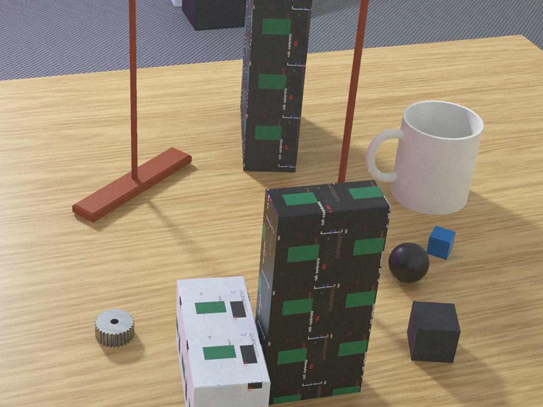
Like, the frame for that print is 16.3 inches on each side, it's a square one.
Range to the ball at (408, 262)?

About 35.9 inches.

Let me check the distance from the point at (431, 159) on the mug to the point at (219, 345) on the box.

About 14.6 inches.

